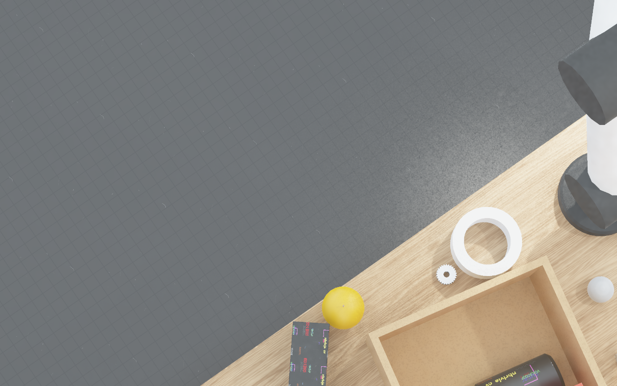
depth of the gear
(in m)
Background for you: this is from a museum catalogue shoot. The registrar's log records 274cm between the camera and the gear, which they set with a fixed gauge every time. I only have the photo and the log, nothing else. 2.74 metres
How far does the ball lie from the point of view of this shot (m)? roughly 2.7 metres
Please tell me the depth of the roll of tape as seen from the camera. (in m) roughly 2.72 metres
